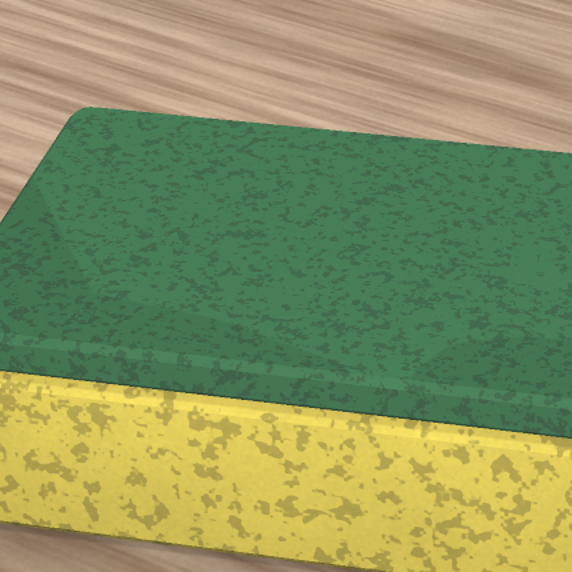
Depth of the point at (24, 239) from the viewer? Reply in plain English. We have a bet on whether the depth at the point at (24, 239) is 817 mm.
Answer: Relative to the camera, the point at (24, 239) sits at a depth of 390 mm.
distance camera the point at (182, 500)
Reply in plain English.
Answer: The distance between the lens and the point at (182, 500) is 375 mm.
